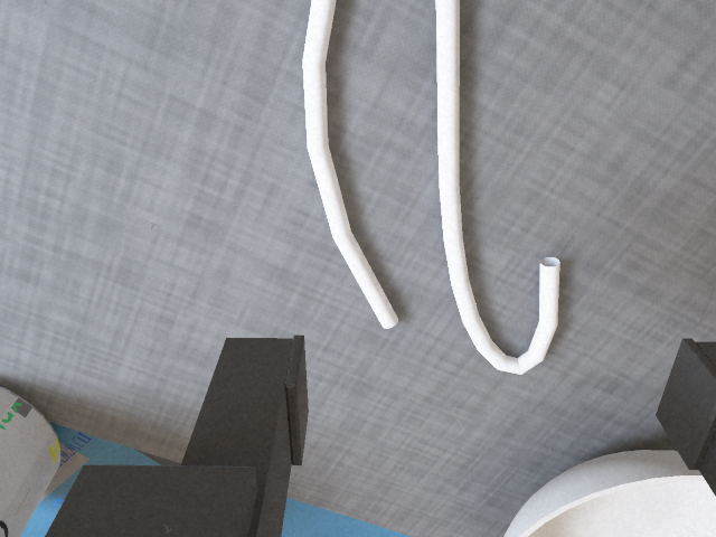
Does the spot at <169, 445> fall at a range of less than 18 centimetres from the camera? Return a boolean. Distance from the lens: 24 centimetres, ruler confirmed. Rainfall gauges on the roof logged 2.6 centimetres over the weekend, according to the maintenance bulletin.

false

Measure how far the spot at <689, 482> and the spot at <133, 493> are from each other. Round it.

26 centimetres

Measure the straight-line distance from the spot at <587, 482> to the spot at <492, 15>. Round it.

16 centimetres

